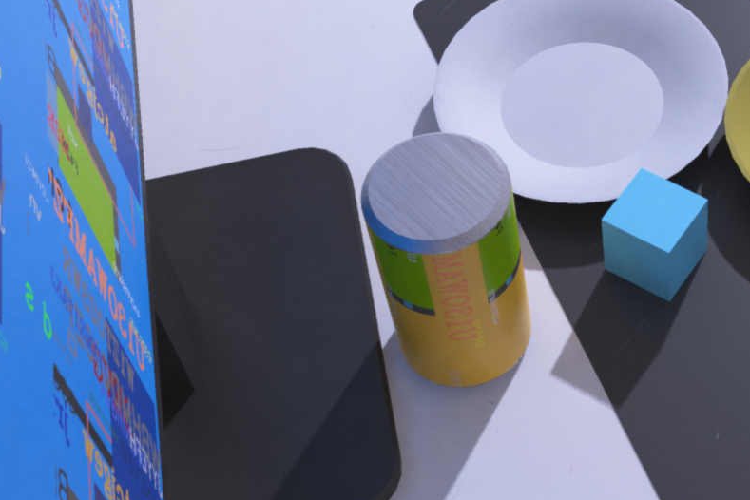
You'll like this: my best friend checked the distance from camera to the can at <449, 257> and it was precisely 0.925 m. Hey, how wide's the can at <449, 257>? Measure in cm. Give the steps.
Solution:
Depth = 92.5 cm (given)
Opposite edges: (381, 278), (519, 241)
Size in the image = sqrt((519 - 381)**2 + (278 - 241)**2) = 143 px
Focal length ~ 1570 px
True size = depth * size in the image / focal length = 92.5 * 143 / 1570 = 8.4 cm
